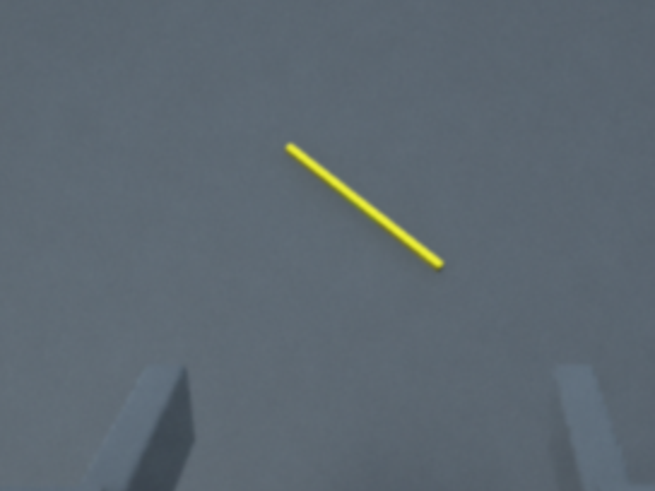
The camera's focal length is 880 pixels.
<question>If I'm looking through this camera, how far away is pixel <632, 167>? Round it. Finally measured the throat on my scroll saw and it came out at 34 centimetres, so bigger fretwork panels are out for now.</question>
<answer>26 centimetres</answer>
